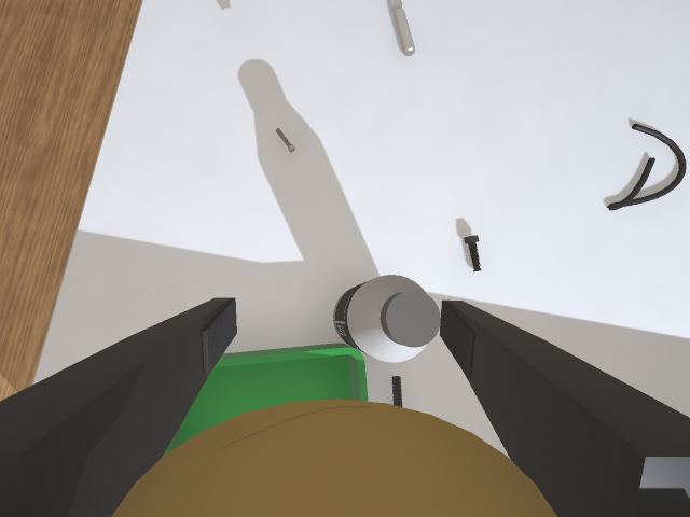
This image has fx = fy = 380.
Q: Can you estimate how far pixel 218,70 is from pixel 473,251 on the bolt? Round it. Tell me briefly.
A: I get 0.28m.
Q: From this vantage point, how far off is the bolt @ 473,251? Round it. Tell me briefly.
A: It's 0.35m away.
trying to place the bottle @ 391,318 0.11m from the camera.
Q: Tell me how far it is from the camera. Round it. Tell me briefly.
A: Roughly 0.2m.
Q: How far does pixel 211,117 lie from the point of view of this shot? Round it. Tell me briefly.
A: The camera is 0.34m from pixel 211,117.
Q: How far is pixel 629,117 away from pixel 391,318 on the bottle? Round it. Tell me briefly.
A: It comes to 0.38m.
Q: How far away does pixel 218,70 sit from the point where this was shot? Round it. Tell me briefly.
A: Its depth is about 0.34m.
